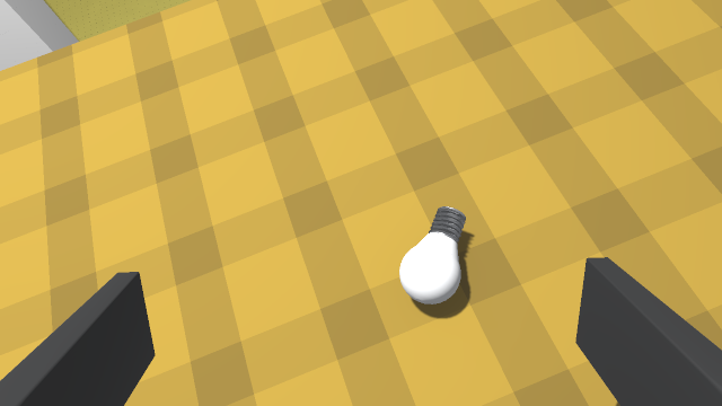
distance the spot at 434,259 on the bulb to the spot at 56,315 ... 0.16 m.
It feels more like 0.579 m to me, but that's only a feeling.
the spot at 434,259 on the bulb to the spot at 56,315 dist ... 0.16 m.
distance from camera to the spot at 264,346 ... 0.192 m.
